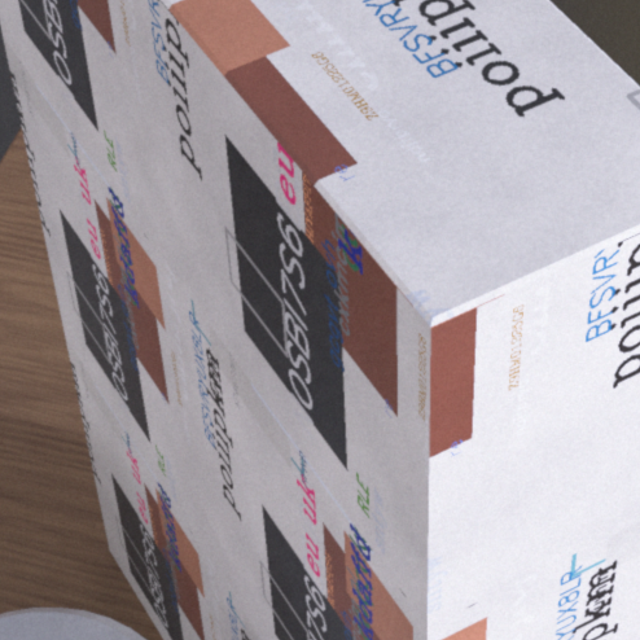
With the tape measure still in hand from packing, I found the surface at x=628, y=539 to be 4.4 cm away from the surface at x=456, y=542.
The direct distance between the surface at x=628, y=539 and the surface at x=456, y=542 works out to 4.4 cm.
